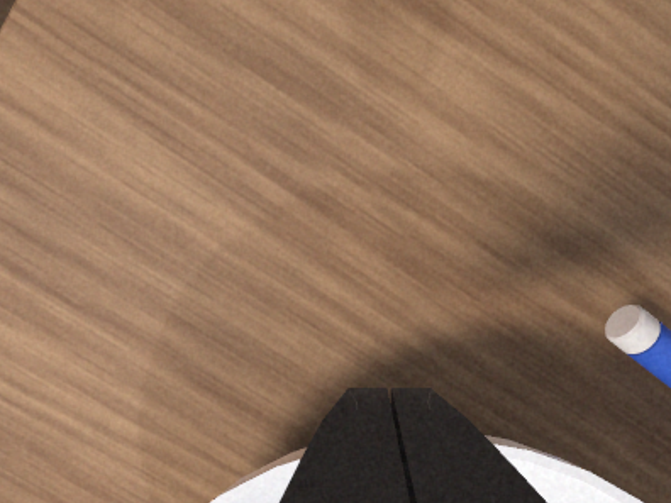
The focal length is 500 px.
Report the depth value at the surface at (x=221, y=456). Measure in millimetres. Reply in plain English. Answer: It's 190 millimeters away.
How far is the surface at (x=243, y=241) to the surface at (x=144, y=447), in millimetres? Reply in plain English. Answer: 88 millimeters or so.
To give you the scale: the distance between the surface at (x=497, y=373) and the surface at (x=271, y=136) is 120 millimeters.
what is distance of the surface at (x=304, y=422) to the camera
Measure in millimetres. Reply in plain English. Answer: Depth: 193 millimeters.
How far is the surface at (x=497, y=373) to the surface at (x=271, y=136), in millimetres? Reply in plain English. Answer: 120 millimeters, going by the figure you gave.
